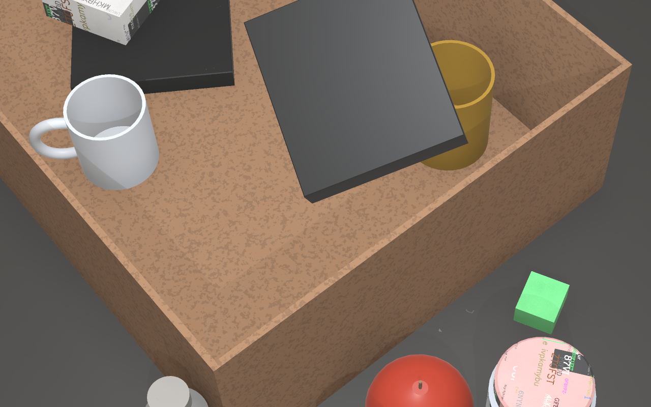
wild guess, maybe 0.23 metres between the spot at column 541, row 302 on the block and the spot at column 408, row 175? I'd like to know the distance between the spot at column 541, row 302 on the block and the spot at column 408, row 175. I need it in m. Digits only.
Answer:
0.175
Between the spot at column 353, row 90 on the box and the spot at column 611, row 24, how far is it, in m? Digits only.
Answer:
0.317
